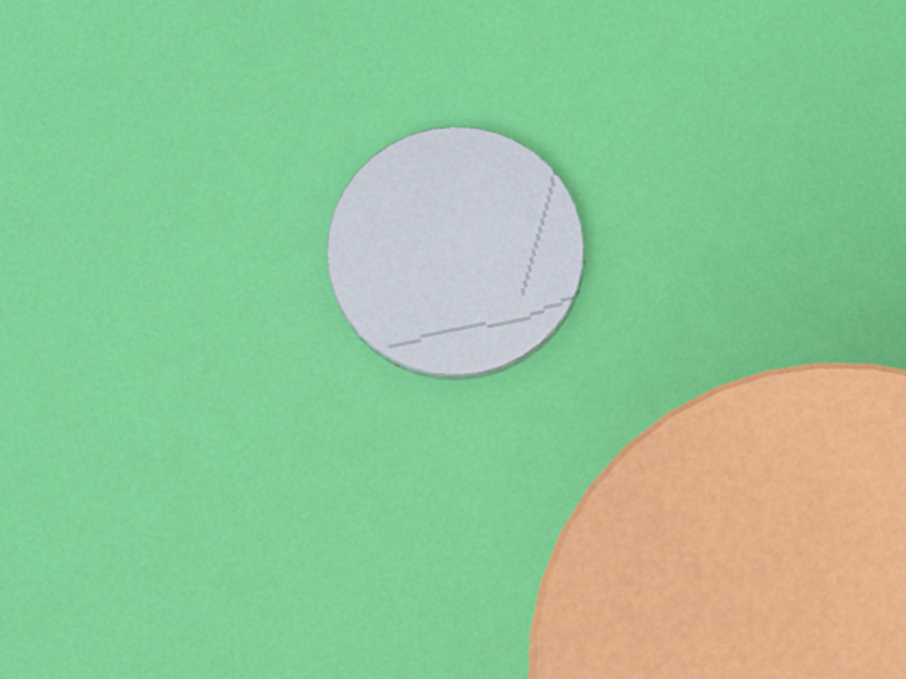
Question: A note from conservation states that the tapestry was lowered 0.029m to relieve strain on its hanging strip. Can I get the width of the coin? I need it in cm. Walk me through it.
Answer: Depth: about 39.4 cm
Opposite edges: (327, 253), (584, 253)
Apparent size = 584 - 327 = 257 px
Focal length: about 4100 px
Actual size = depth * apparent size / focal length = 39.4 * 257 / 4100 = 2.5 cm
